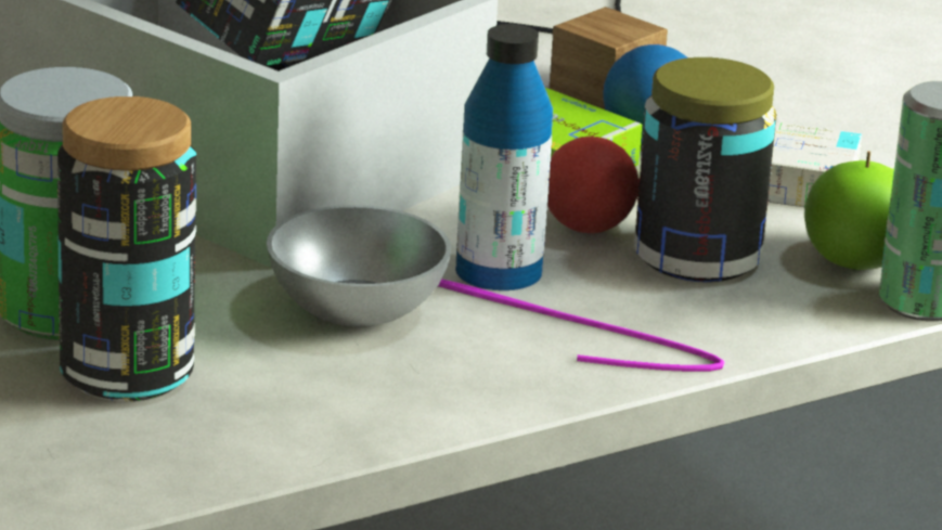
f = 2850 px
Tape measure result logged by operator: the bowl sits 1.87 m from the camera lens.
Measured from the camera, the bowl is 1.87 m away.
